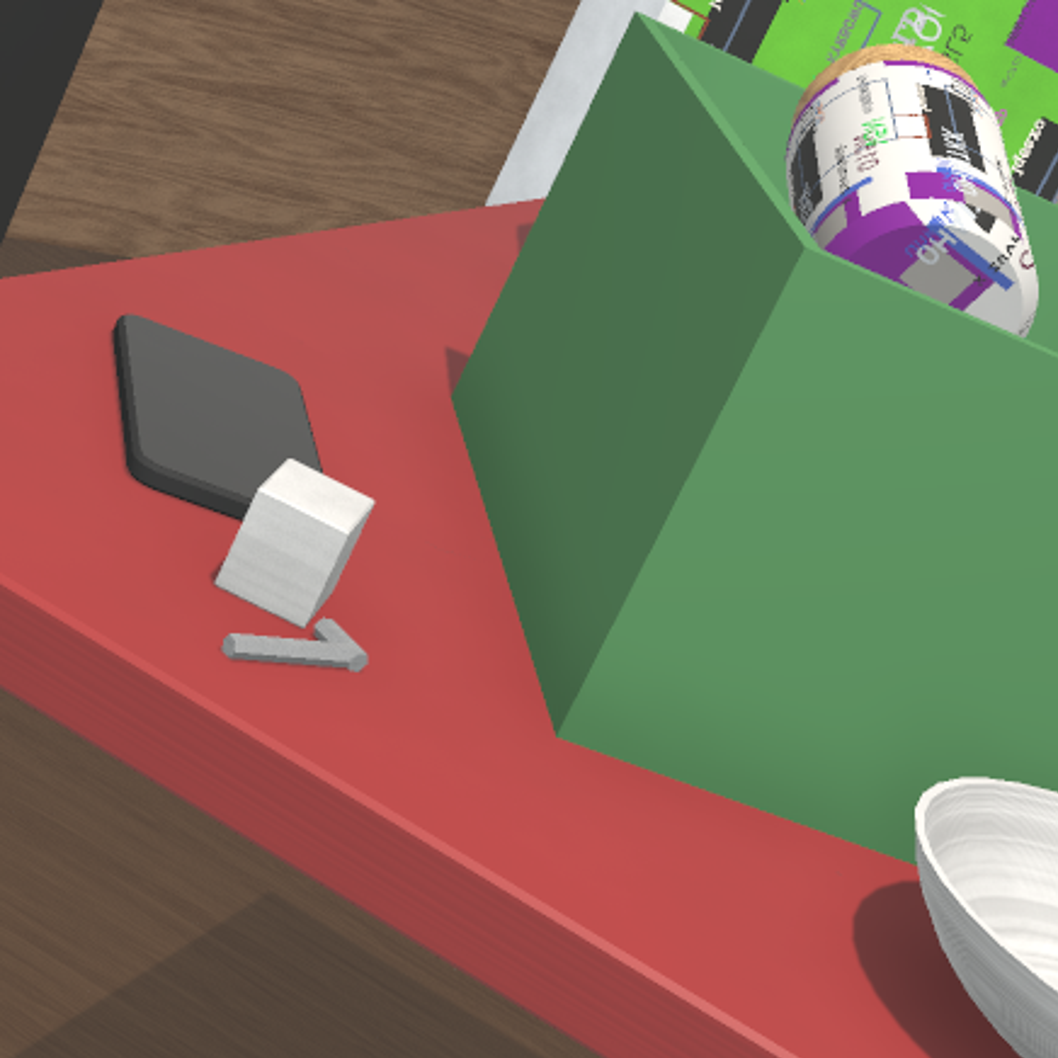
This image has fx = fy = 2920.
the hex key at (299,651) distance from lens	848 mm
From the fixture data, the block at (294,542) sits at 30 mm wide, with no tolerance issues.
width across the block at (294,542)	30 mm
